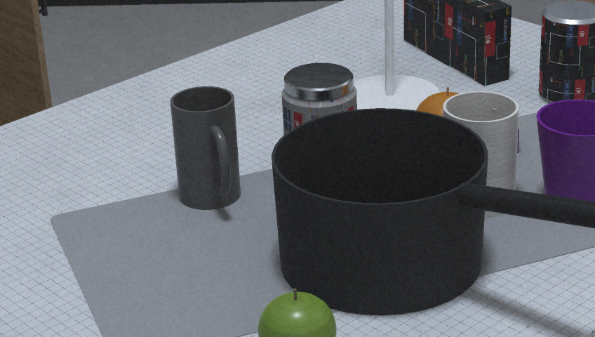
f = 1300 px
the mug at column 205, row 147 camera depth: 132.9 centimetres
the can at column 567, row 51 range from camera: 152 centimetres
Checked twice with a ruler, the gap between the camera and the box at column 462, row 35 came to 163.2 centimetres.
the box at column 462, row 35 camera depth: 163.2 centimetres
